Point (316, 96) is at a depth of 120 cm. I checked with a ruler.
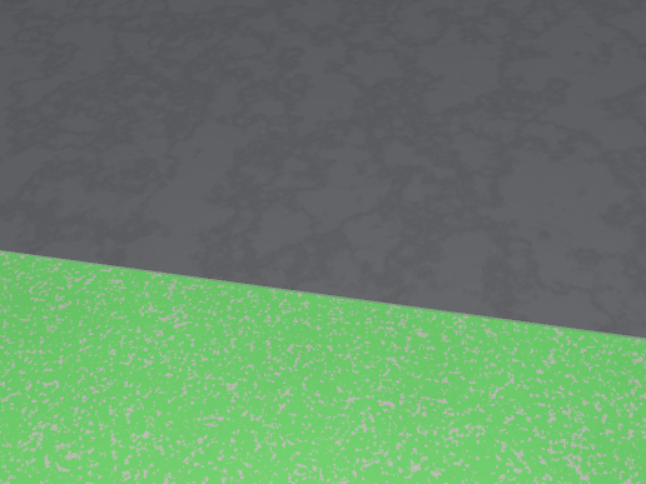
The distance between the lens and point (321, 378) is 11.8 cm.
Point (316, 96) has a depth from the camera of 120 cm.
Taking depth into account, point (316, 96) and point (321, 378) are 111.8 cm apart.
